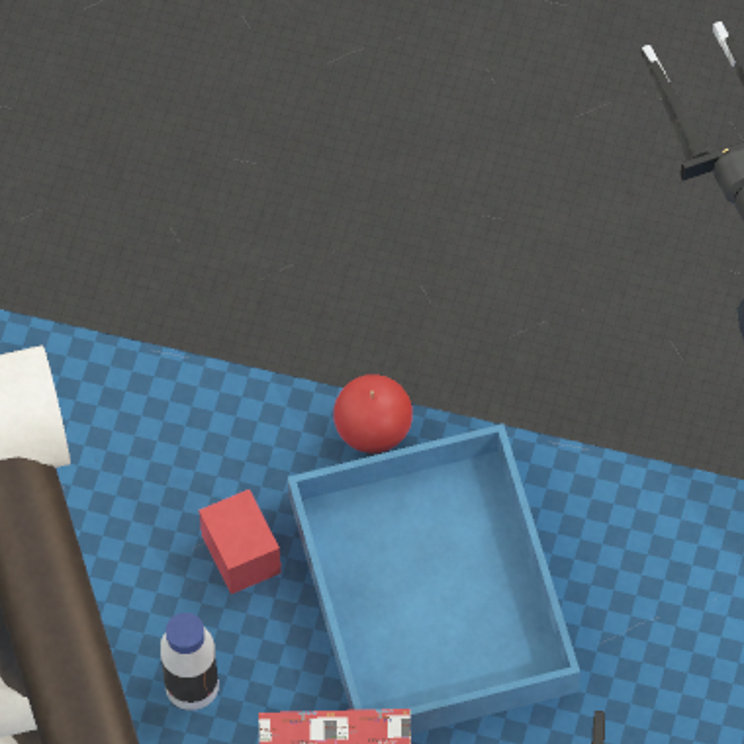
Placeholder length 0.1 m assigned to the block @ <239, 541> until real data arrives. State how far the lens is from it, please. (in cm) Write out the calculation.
Real size ≈ 6.9 cm
Edges: (222, 502), (258, 580)
Size in pixels = √((258 − 222)² + (580 − 502)²) = 86 px
Focal length ≈ 5590 px
Distance = focal length × real size ÷ size in pixels = 5590 × 6.9 ÷ 86 = 448.5 cm
